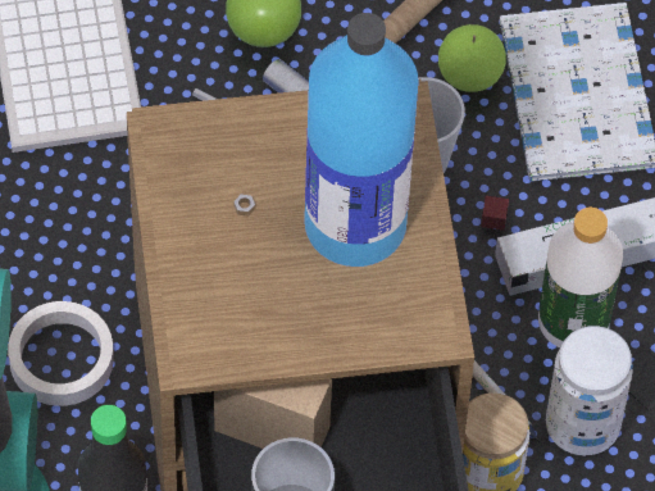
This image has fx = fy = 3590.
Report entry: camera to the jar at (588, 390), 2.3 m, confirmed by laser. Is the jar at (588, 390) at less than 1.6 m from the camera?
no

